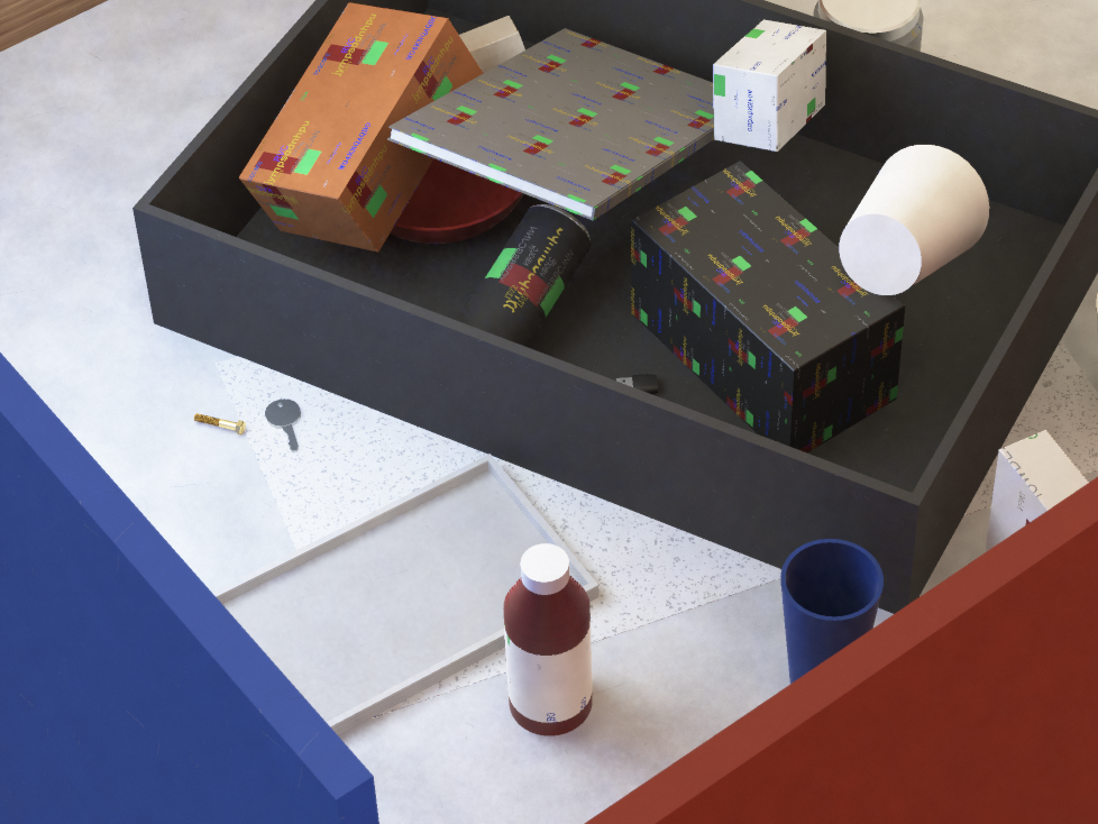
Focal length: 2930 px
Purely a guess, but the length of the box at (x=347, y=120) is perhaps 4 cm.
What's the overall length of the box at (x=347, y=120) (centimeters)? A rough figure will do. roughly 19 cm
